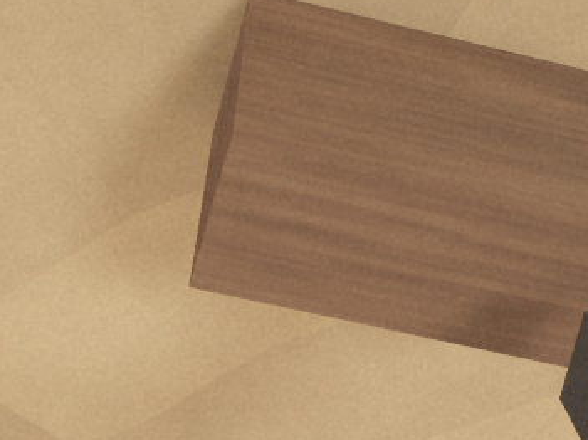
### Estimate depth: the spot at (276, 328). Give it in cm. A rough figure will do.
20 centimeters

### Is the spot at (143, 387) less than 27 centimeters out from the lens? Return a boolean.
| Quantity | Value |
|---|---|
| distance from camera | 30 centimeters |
false

